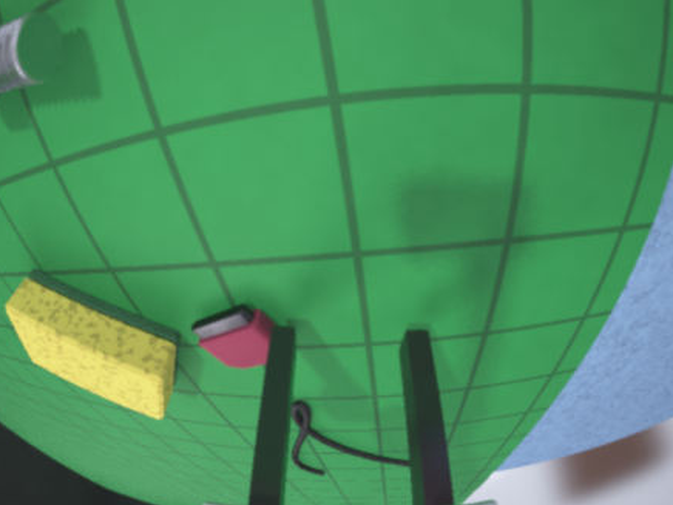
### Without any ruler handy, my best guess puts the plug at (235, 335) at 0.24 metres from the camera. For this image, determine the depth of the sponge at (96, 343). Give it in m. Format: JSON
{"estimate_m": 0.127}

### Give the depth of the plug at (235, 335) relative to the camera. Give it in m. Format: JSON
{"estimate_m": 0.133}

